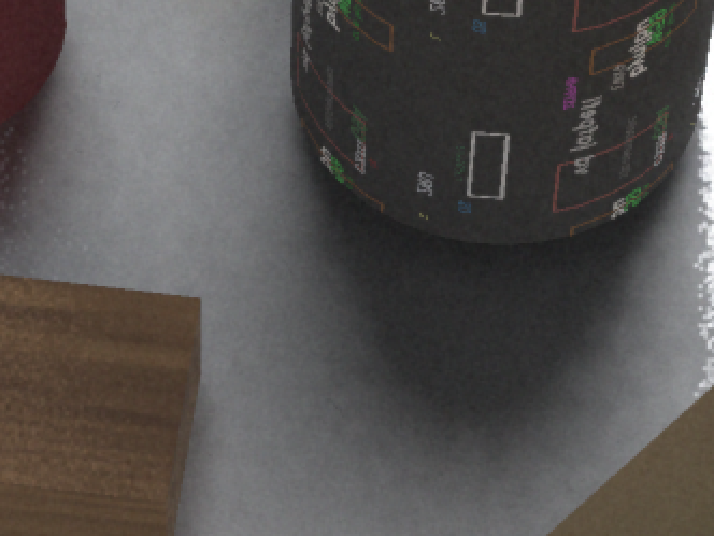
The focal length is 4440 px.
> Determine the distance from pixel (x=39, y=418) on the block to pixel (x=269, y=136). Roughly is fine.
It comes to 0.09 m.
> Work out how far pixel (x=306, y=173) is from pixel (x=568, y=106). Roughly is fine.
About 0.07 m apart.
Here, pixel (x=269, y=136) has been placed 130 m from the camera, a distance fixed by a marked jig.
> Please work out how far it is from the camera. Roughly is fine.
It looks closer to 0.82 m, so I'd double-check that 130 m.
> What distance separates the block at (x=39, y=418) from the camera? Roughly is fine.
That's 0.76 m.
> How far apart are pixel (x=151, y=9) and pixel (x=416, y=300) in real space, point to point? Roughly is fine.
Straight line: 0.08 m.
